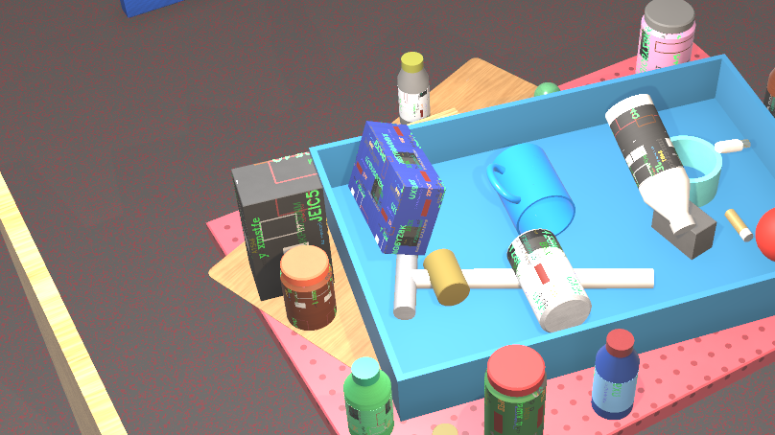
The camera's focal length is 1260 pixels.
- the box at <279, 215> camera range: 4.8 feet
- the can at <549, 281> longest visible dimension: 0.4 feet
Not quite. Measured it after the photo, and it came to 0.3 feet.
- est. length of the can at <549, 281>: 0.3 feet
